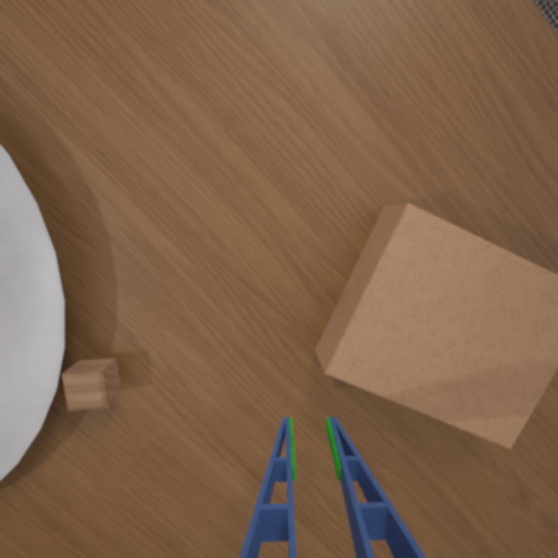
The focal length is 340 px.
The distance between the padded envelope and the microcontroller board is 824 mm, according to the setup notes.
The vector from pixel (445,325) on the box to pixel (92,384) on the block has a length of 161 mm.
